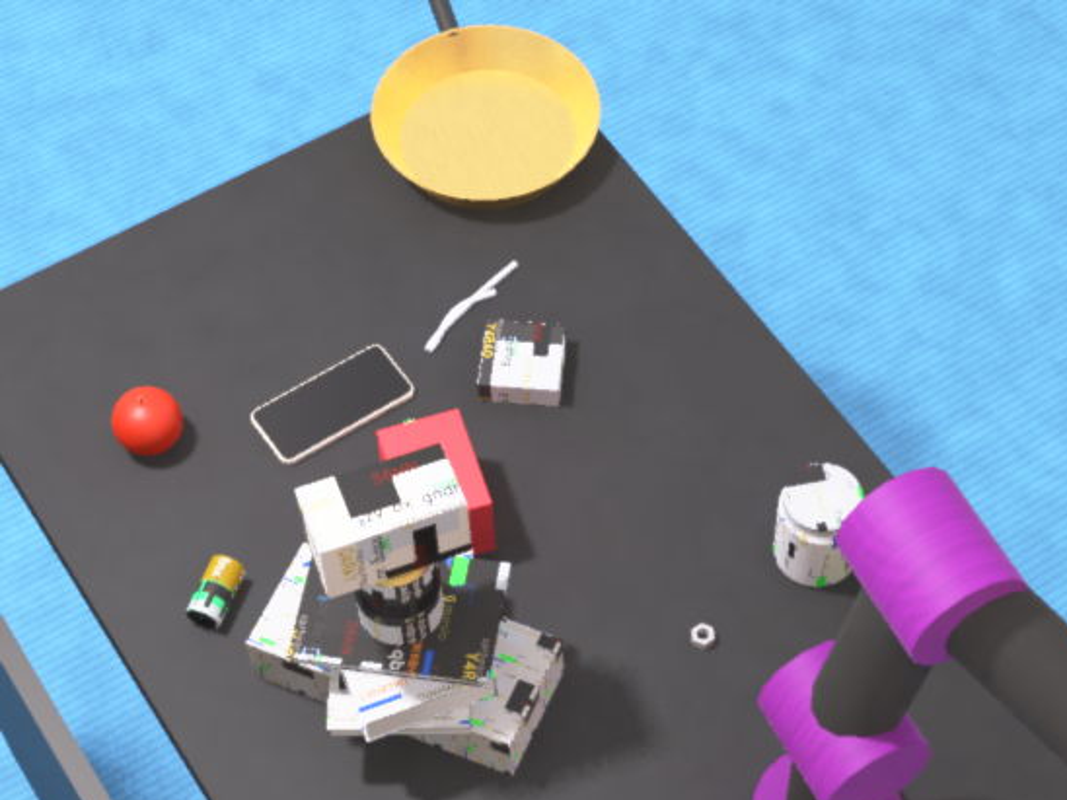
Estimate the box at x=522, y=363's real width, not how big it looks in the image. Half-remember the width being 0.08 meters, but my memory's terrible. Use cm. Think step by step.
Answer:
Distance ≈ 230.3 cm
Edges: (481, 359), (561, 365)
Span in the image = √((561 − 481)² + (365 − 359)²) = 80 px
Focal length ≈ 2350 px
Actual span = distance × span in the image / focal length = 230.3 × 80 / 2350 = 7.8 cm
